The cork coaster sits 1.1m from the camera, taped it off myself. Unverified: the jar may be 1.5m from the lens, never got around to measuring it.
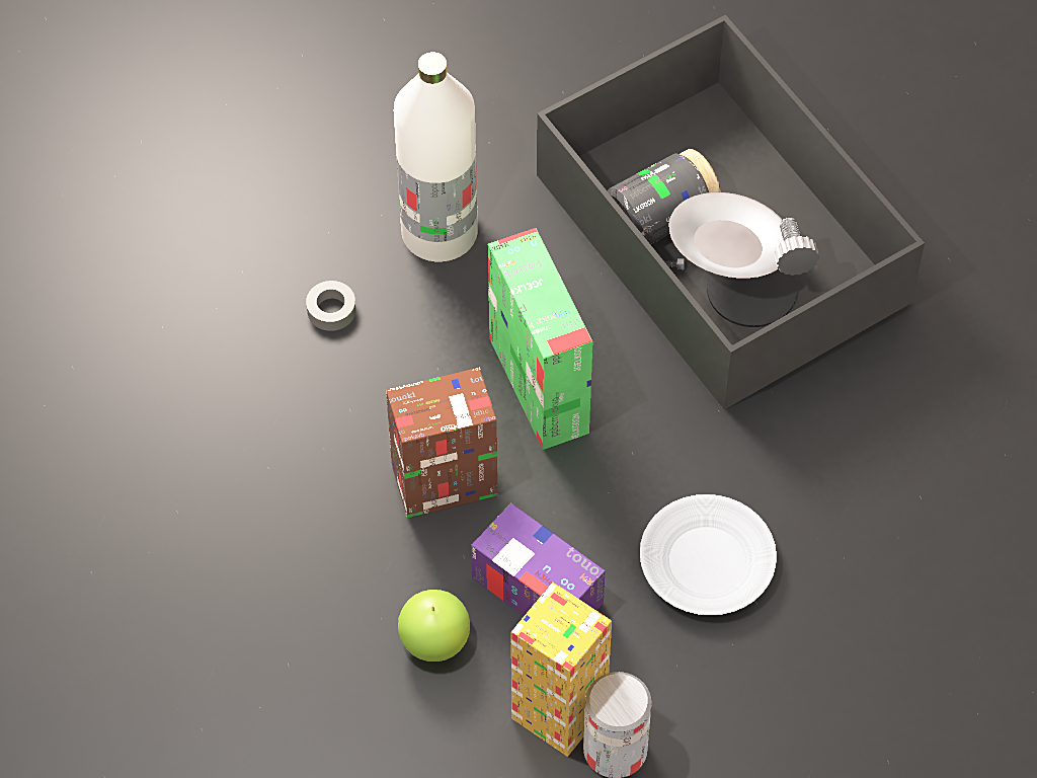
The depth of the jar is 3.25m.
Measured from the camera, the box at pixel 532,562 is 3.01m away.
